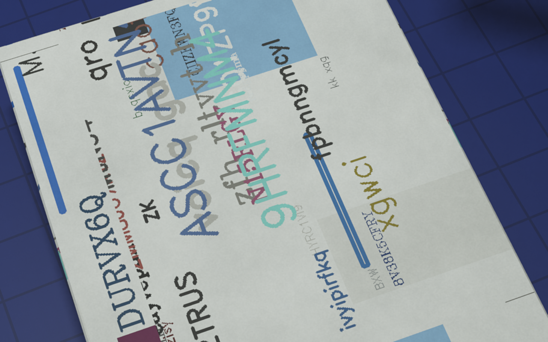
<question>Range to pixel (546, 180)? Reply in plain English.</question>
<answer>Estimated at 559mm.</answer>
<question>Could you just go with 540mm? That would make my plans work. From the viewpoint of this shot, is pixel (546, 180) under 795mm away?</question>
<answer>Yes</answer>
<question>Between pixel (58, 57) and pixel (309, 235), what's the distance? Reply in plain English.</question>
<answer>Just about 133mm.</answer>
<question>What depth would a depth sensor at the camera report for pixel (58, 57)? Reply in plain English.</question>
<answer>The depth is 547mm.</answer>
